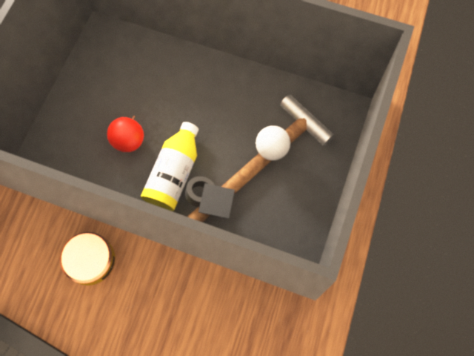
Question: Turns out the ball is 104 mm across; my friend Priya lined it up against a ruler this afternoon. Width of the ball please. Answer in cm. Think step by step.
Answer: Physical size = 10.4 cm (your figure)
There's nothing to calculate: the width is 10.4 cm.
